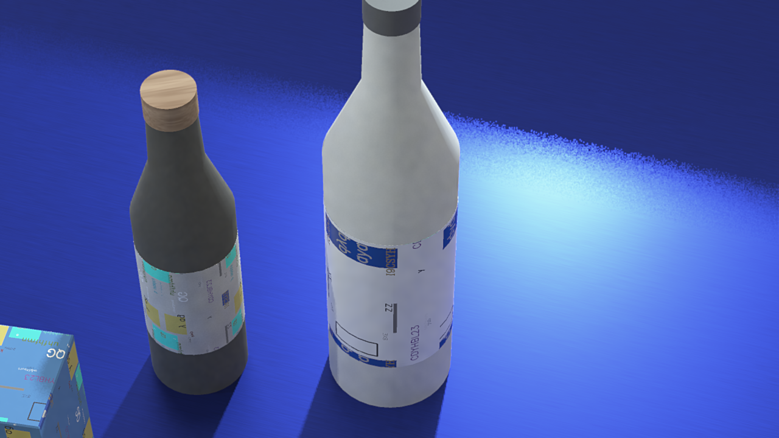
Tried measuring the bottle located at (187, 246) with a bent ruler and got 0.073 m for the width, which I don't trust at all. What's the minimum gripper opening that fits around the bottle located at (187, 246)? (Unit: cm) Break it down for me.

Distance ≈ 105.5 cm
Opposite edges: (133, 237), (237, 226)
Size in the image = √((237 − 133)² + (237 − 226)²) = 105 px
Focal length ≈ 1860 px
Physical size = distance × size in the image ÷ focal length = 105.5 × 105 ÷ 1860 = 6.0 cm
